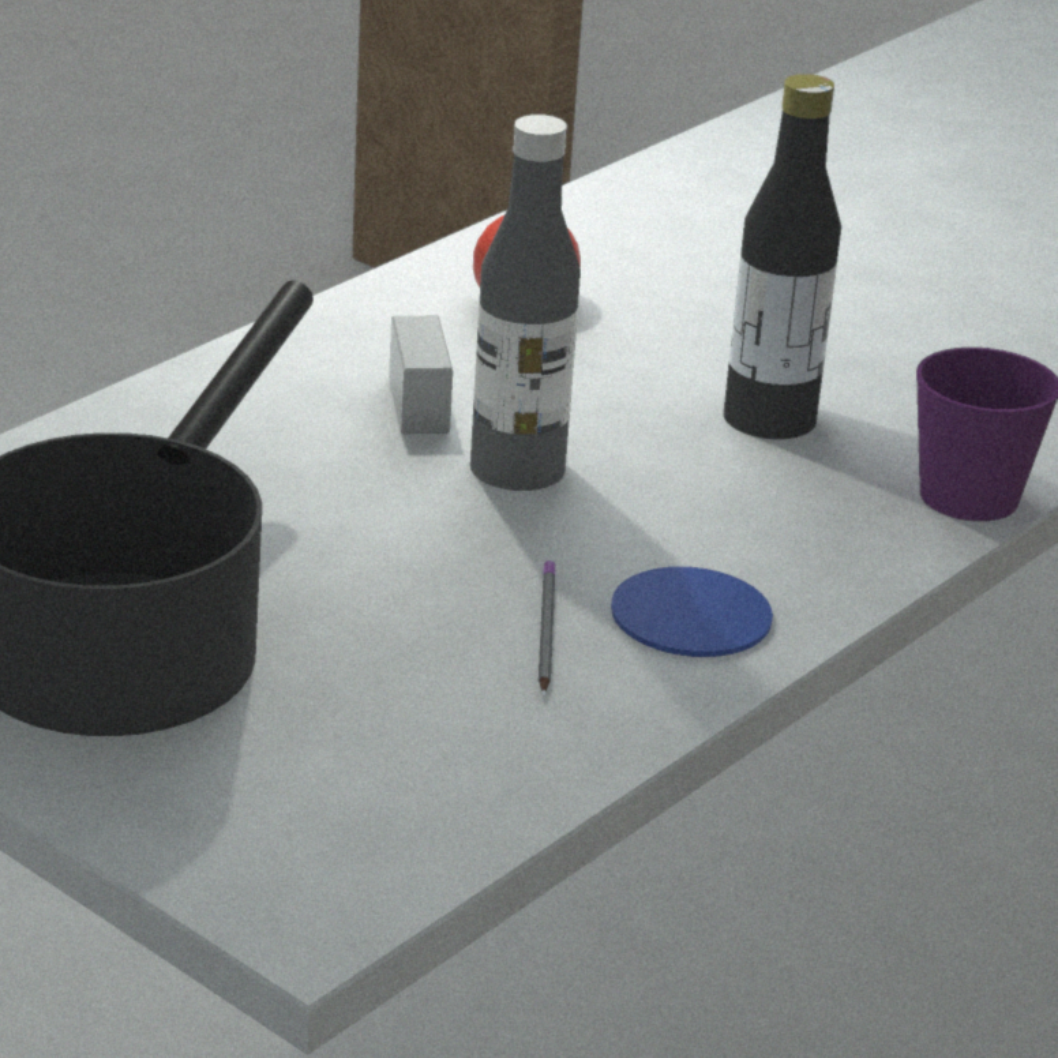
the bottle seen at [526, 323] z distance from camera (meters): 1.64
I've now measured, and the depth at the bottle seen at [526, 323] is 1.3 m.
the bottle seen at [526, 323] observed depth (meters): 1.3
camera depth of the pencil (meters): 1.23
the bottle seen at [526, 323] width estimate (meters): 0.05
